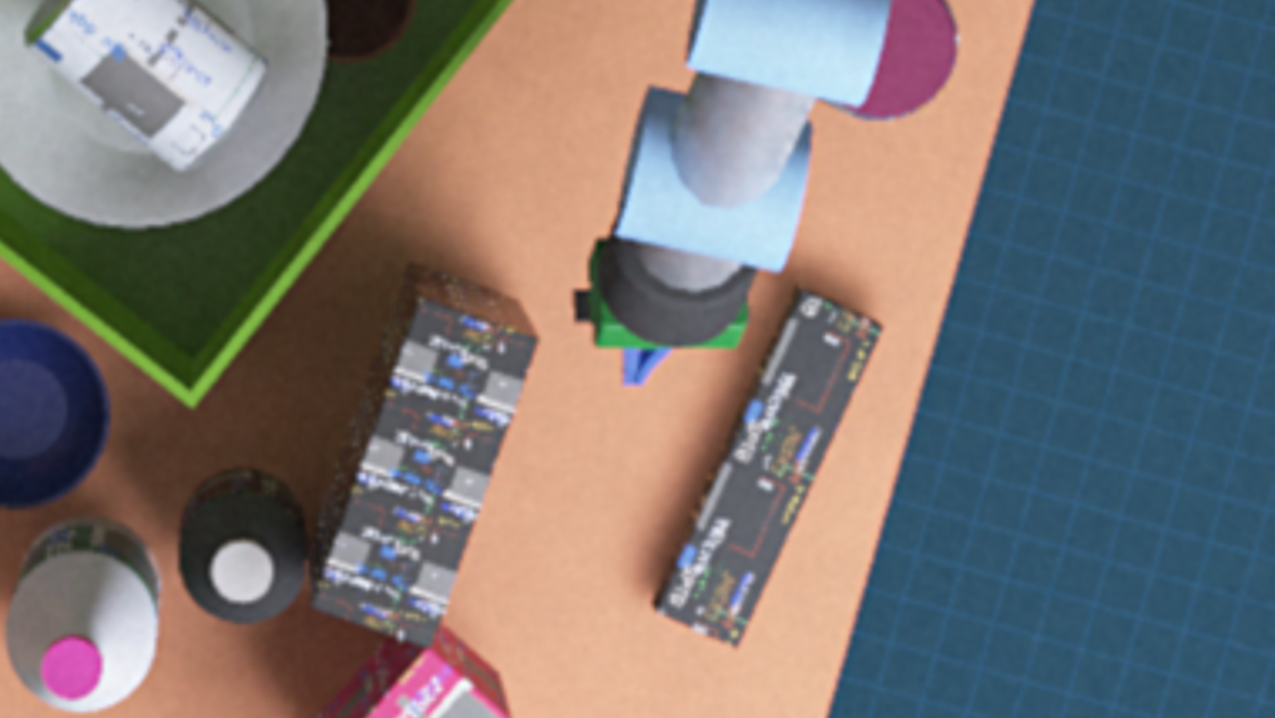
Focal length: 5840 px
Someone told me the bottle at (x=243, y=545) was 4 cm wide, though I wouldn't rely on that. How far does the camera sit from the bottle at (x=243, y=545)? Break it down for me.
True size ≈ 6.6 cm
Opposite edges: (179, 545), (307, 545)
Size in the image = 307 - 179 = 128 px
Distance = focal length * true size / size in the image = 5840 * 6.6 / 128 = 301.1 cm
